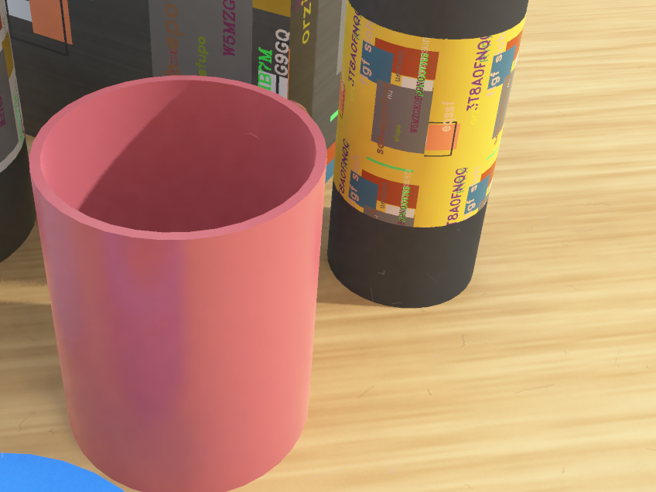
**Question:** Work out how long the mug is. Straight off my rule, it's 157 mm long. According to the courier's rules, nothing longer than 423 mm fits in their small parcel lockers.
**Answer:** 157 mm

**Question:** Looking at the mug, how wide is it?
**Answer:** roughly 93 mm

